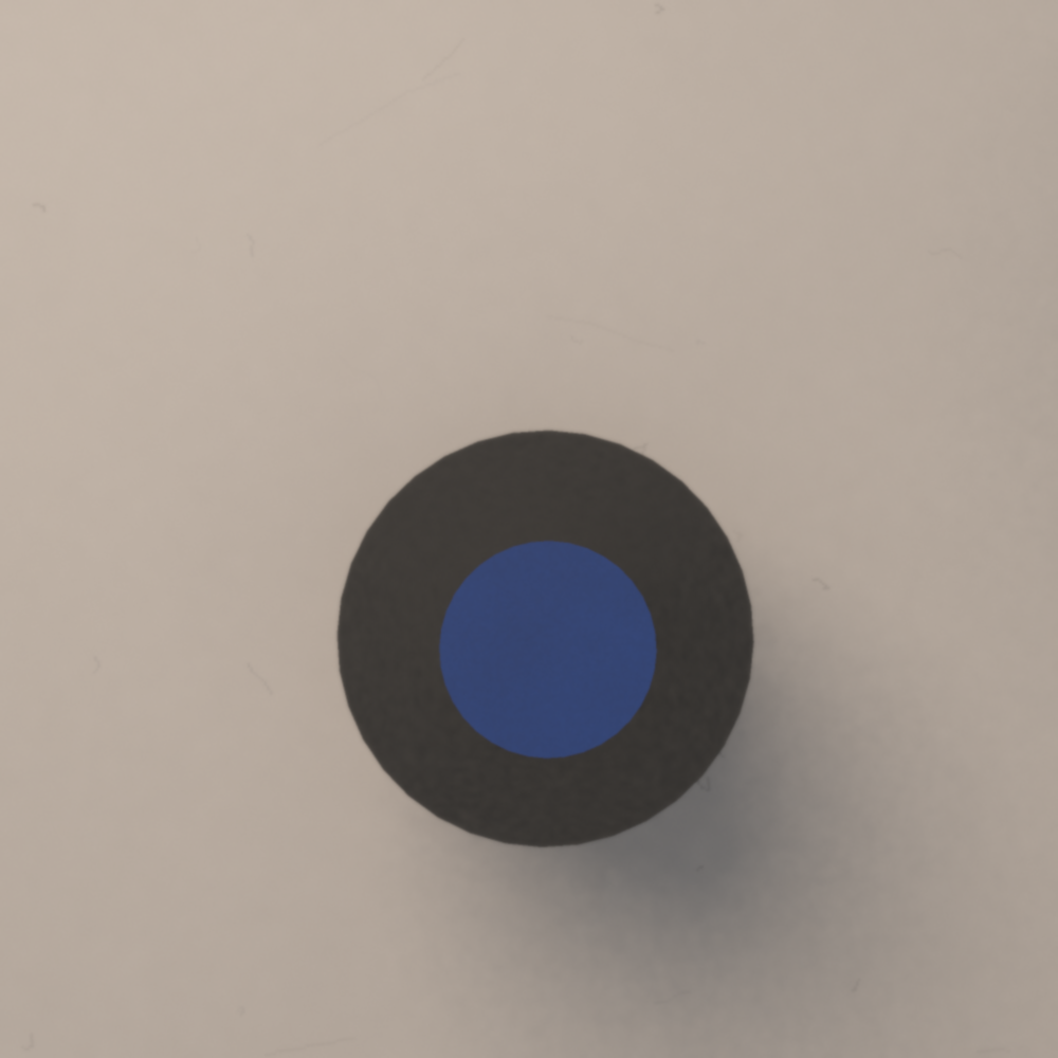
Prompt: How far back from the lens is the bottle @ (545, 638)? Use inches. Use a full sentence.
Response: The bottle @ (545, 638) has a depth from the camera of 13.3 in.

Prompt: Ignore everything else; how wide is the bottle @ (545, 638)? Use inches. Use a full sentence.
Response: The width of the bottle @ (545, 638) is 2.6 in.

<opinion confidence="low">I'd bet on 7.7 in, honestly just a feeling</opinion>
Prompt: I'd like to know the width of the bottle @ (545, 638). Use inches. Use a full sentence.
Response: The bottle @ (545, 638) has a width of 2.6 in.

